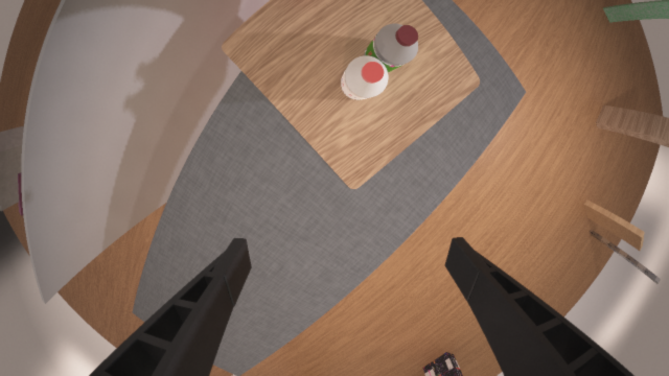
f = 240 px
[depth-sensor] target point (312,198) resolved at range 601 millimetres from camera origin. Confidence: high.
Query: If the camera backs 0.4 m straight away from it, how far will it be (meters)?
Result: 1.001 m
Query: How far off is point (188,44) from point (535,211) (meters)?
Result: approx. 2.708 m
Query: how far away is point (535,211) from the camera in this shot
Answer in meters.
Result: approx. 1.7 m
